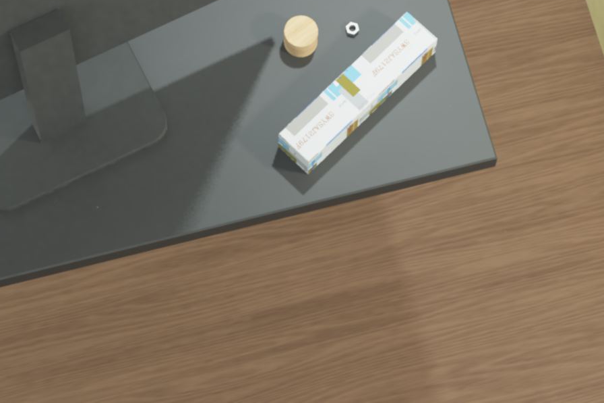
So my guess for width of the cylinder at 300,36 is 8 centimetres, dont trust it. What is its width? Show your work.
Distance from the camera ≈ 279.6 cm
Opposite edges: (284, 36), (317, 36)
Apparent size = 317 - 284 = 33 px
Focal length ≈ 2510 px
True size = distance from the camera · apparent size / focal length = 279.6 · 33 / 2510 = 3.7 cm
